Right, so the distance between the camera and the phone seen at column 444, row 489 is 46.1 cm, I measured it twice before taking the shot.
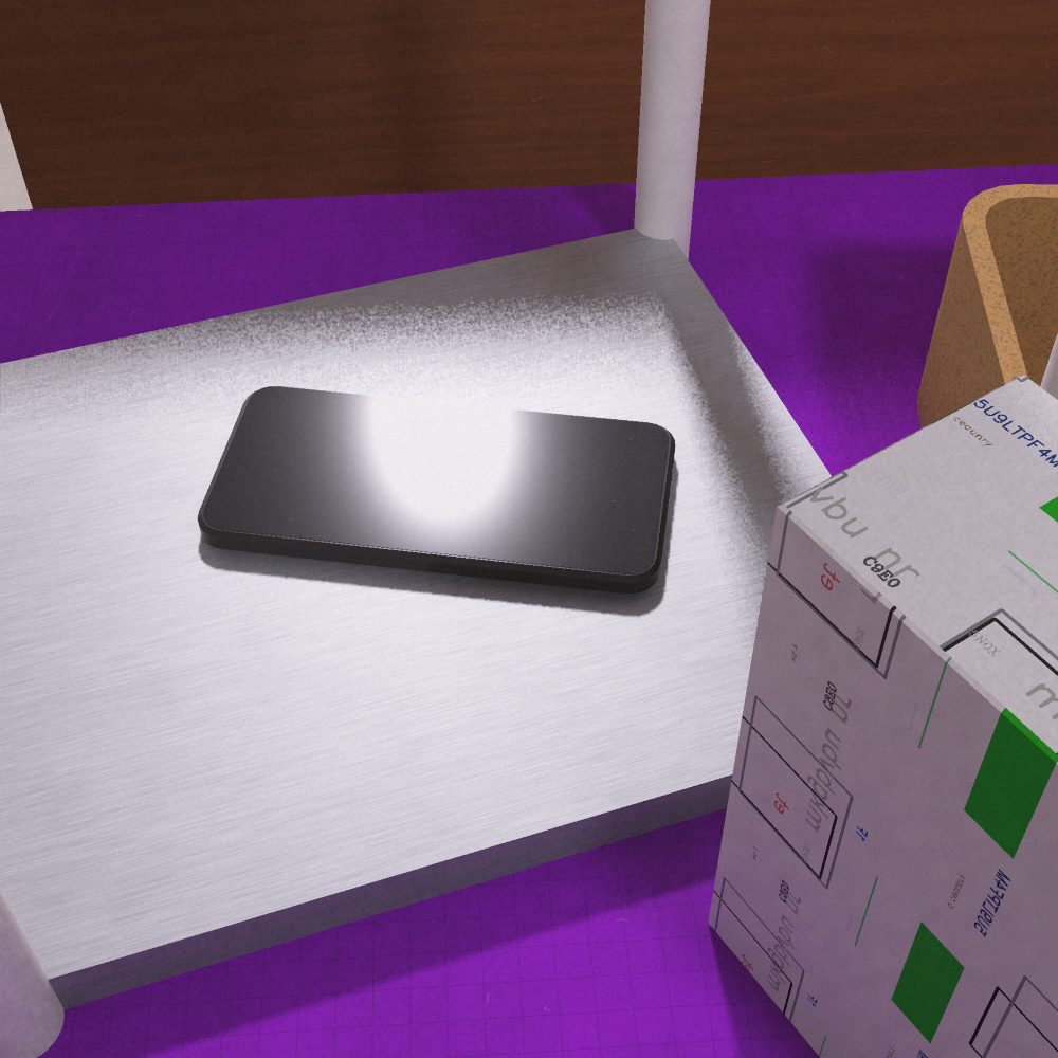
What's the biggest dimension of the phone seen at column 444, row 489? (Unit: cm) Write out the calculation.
Distance = 46.1 cm (your figure)
Endpoints: (219, 461), (666, 511)
Size in pixels = sqrt((666 - 219)^2 + (511 - 461)^2) = 450 px
Focal length: about 1500 px
Physical size = distance * size in pixels / focal length = 46.1 * 450 / 1500 = 13.8 cm
